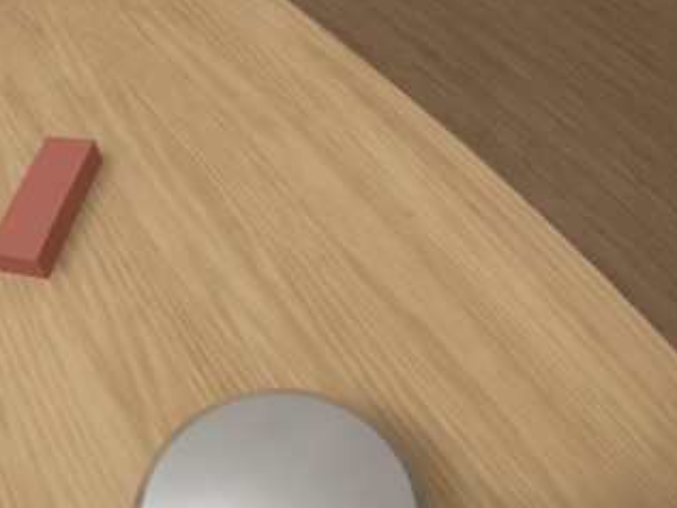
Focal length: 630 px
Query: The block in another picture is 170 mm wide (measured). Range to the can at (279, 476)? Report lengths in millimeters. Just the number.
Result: 167
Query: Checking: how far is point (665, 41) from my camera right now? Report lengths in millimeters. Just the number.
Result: 1552
